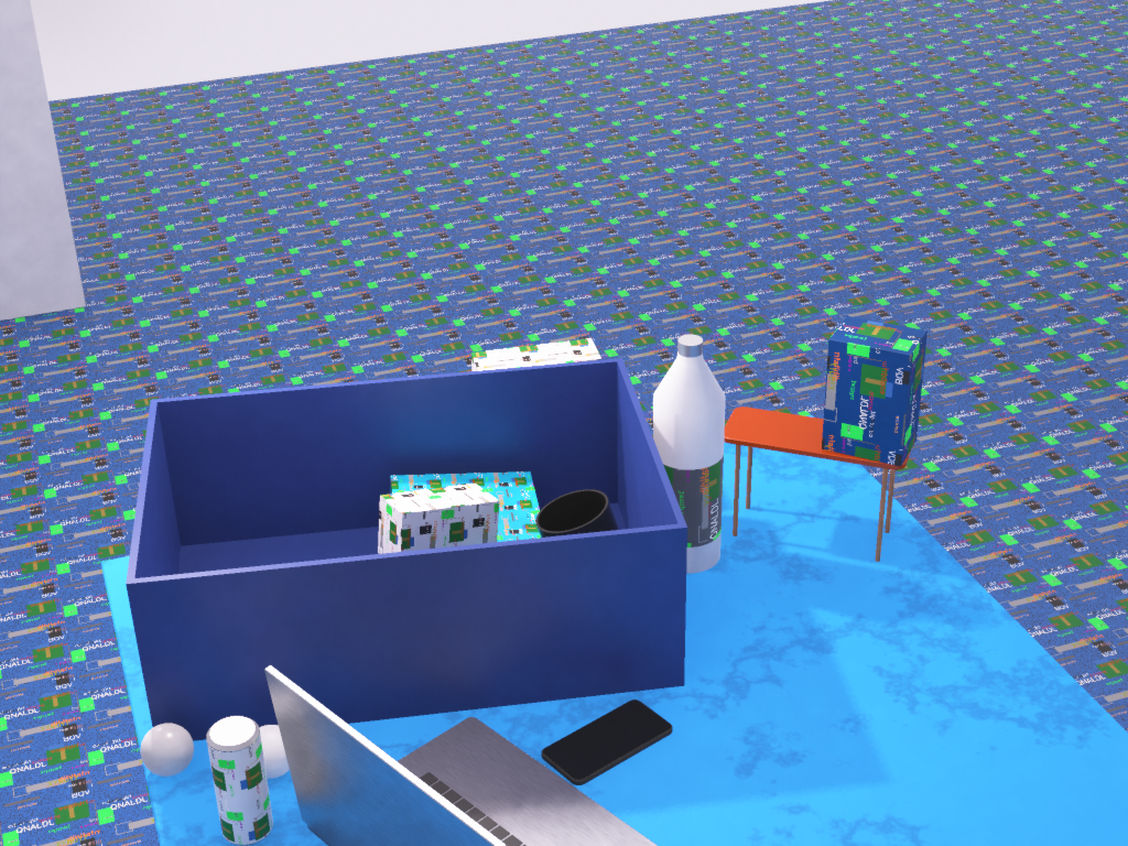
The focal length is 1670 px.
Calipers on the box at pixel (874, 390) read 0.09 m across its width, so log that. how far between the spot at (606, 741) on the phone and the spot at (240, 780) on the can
I get 0.32 m.
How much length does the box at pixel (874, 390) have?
0.13 m end to end.
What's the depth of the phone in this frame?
1.45 m from the camera.
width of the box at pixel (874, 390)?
0.09 m wide.
